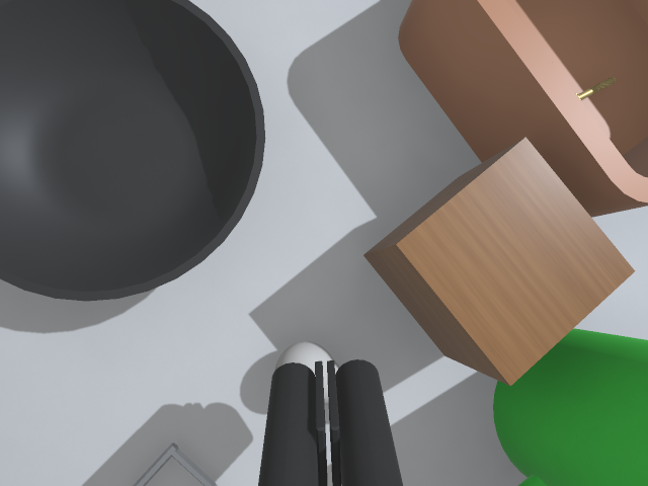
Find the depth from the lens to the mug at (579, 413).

The mug at (579, 413) has a depth from the camera of 5.2 inches.

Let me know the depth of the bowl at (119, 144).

Along the camera's viewing axis, the bowl at (119, 144) is 6.7 inches out.

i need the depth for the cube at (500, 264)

The camera depth at the cube at (500, 264) is 5.2 inches.

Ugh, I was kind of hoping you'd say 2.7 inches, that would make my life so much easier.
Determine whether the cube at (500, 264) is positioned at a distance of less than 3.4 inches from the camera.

No.

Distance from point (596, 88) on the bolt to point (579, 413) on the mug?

Point (579, 413) on the mug and point (596, 88) on the bolt are 5.3 inches apart.

